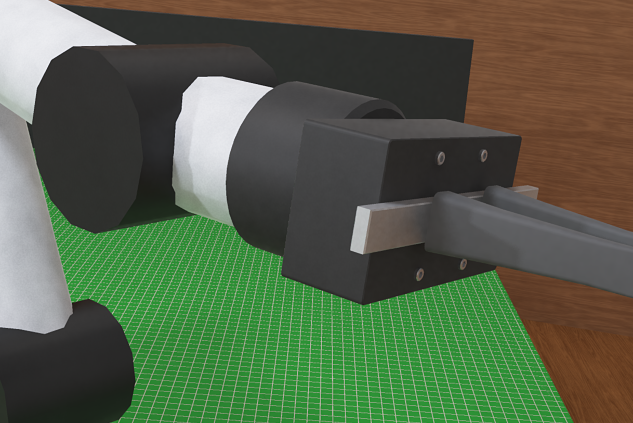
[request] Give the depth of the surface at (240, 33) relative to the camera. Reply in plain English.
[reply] The surface at (240, 33) sits about 1759 mm away.
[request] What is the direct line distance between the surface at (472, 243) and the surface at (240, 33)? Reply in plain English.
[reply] ~1463 mm
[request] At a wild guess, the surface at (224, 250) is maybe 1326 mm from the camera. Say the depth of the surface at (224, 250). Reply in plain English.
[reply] The camera is 1319 mm from the surface at (224, 250).
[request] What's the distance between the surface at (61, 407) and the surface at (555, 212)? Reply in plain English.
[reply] The distance is about 338 mm.
